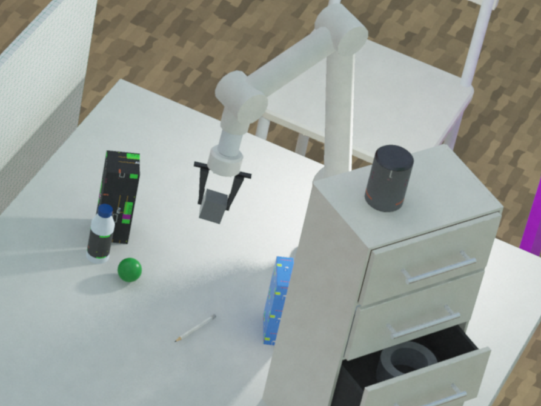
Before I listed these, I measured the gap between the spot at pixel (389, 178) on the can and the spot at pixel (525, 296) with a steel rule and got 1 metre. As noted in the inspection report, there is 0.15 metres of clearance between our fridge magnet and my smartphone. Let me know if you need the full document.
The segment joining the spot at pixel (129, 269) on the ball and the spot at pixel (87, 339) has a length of 0.2 metres.
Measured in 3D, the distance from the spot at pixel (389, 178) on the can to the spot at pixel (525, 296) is 1 metre.
